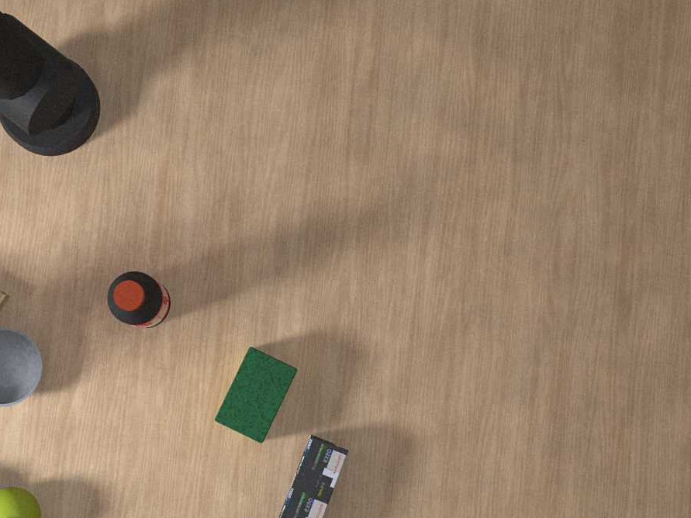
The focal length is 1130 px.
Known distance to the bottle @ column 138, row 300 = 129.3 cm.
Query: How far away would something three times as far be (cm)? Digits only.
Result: 387.9
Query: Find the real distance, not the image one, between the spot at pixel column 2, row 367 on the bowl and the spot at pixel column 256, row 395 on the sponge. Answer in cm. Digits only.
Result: 32.7
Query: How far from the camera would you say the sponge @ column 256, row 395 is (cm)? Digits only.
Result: 138.9
